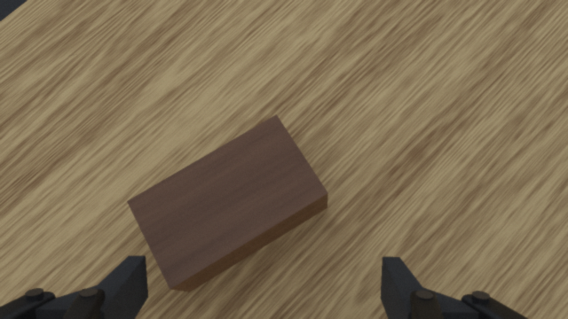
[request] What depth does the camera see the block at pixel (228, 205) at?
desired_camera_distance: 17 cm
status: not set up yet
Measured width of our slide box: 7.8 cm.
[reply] I'd say 15.8 cm.
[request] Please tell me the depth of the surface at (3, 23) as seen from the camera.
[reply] It's roughly 22 cm from the lens.
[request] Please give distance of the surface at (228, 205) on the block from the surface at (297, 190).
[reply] About 2.4 cm.
